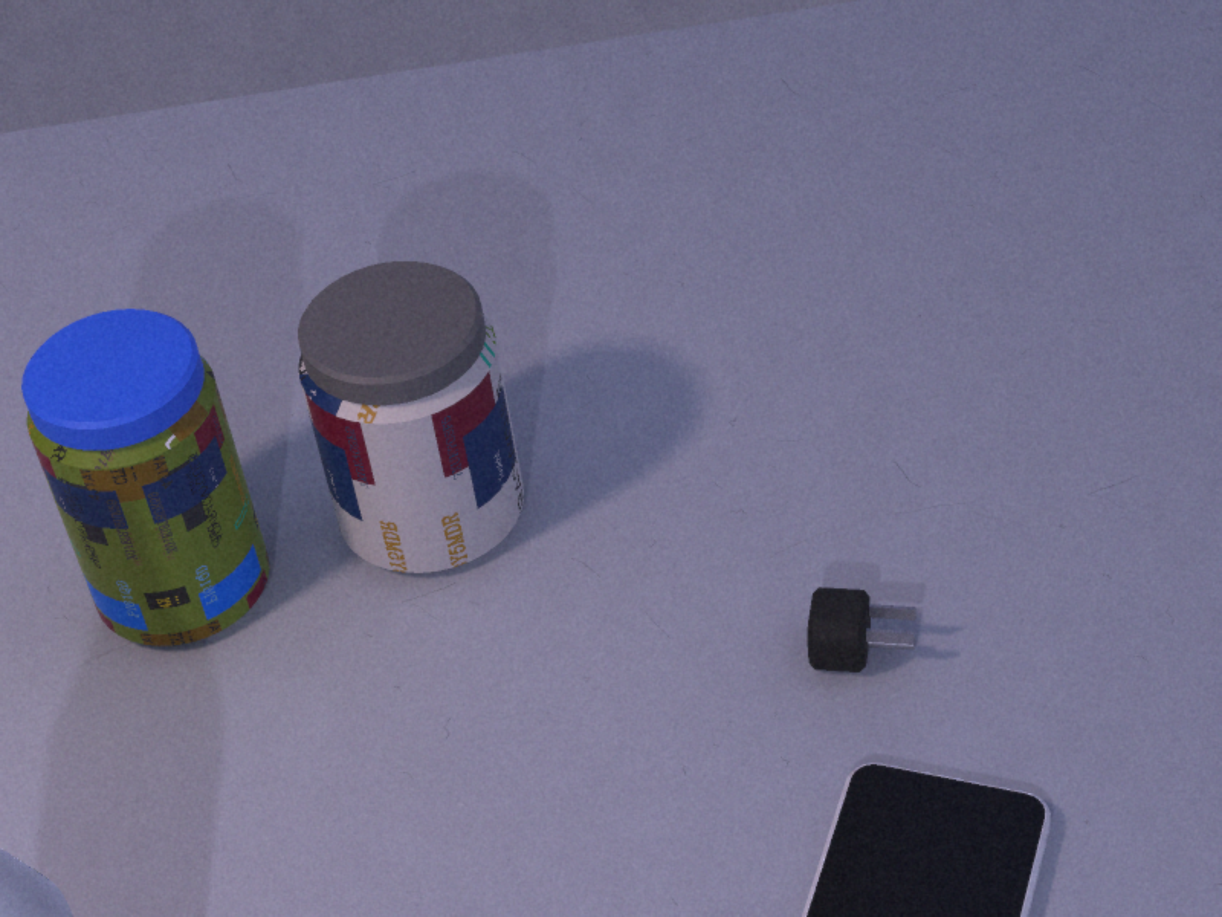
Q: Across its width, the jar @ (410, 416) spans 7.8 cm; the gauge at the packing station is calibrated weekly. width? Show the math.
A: True size = 7.8 cm (your figure)
No estimate is needed, so the answer is 7.8 cm.
